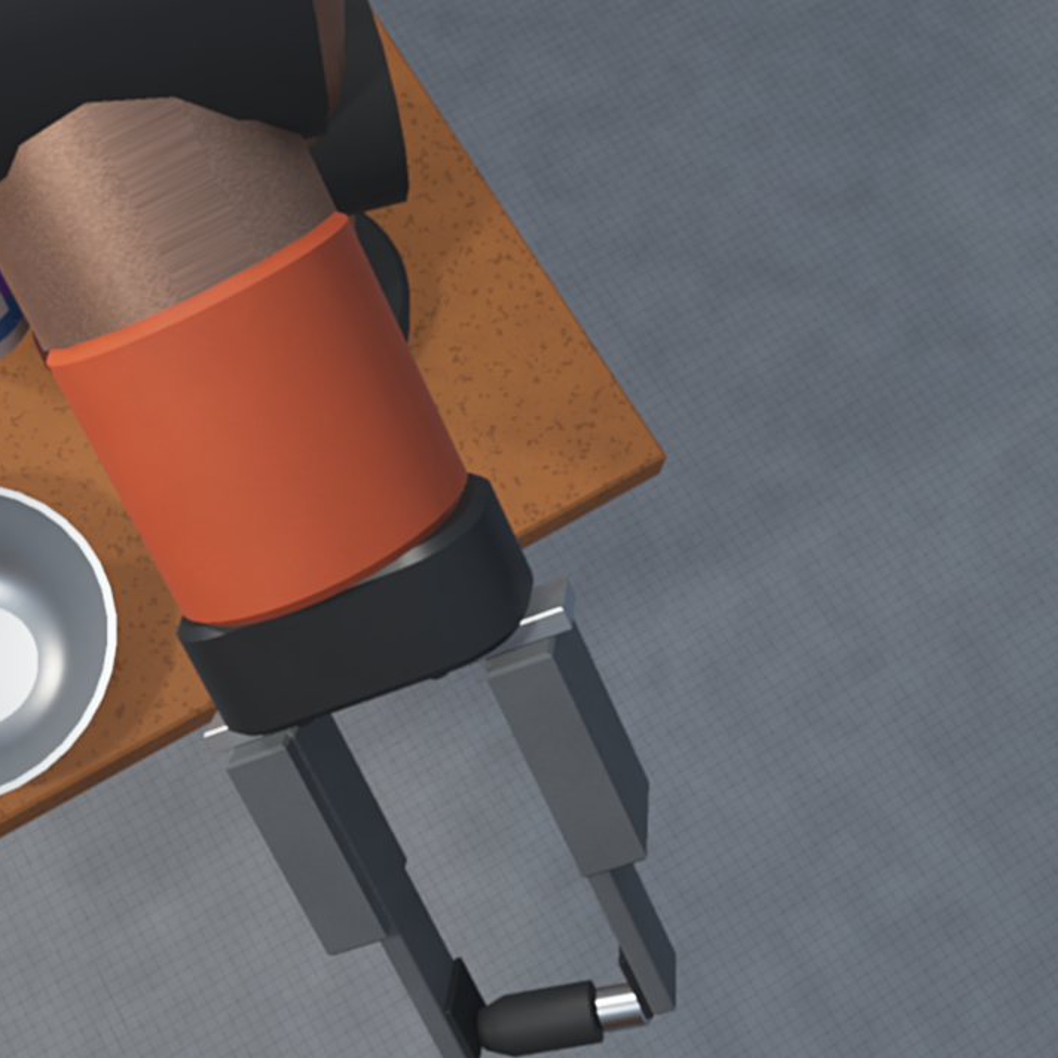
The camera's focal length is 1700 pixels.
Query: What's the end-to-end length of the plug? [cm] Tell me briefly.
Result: The longest visible dimension of the plug is 4.1 cm.
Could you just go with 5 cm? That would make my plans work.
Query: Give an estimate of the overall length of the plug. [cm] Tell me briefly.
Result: The overall length of the plug works out to 4.1 cm.
